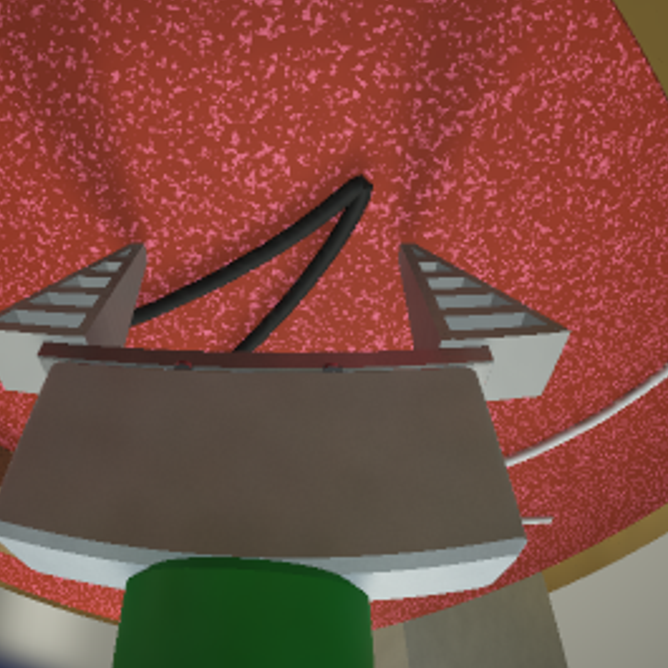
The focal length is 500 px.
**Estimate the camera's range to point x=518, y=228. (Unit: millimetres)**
approx. 169 millimeters

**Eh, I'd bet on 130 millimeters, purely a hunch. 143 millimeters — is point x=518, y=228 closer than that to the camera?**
no

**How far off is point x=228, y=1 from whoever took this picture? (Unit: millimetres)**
approx. 107 millimeters

